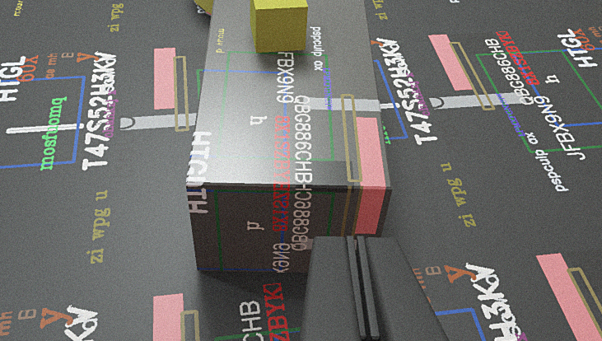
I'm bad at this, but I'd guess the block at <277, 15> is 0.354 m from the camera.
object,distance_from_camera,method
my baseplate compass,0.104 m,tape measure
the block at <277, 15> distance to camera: 0.277 m
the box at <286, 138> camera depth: 0.253 m
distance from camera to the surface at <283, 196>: 0.24 m
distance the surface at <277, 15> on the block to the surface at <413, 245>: 0.124 m
